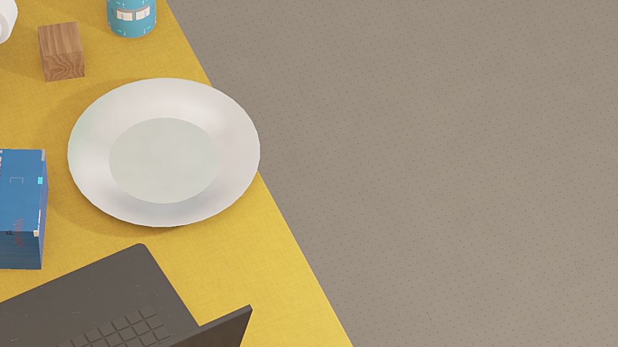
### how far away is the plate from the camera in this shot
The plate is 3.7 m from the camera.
3.7 m

